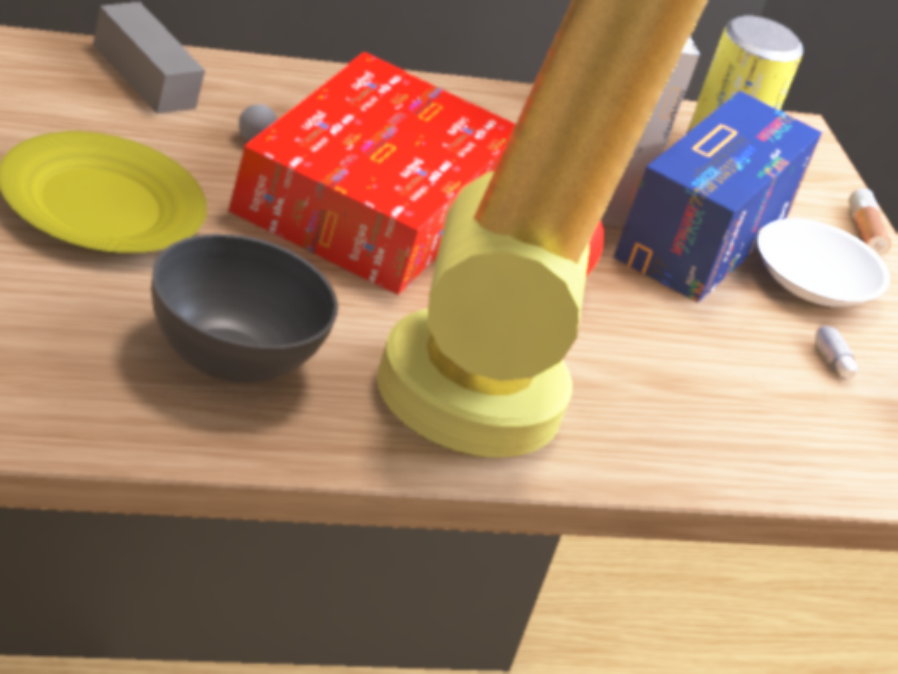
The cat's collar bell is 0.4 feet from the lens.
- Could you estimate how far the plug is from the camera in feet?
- About 6.1 feet from the camera.
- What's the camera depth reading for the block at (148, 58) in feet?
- Roughly 6.3 feet from the viewpoint.
